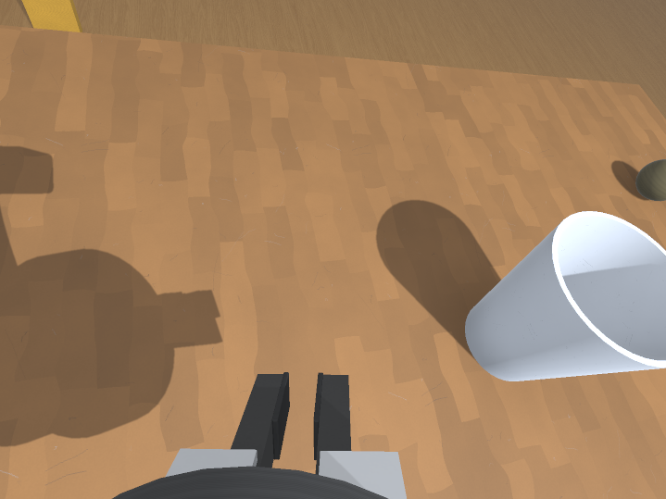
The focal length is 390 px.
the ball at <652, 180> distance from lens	36.9 cm.
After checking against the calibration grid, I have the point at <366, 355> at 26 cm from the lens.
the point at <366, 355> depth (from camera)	26 cm.
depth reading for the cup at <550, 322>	20.1 cm.
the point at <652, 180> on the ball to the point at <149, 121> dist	47.5 cm.
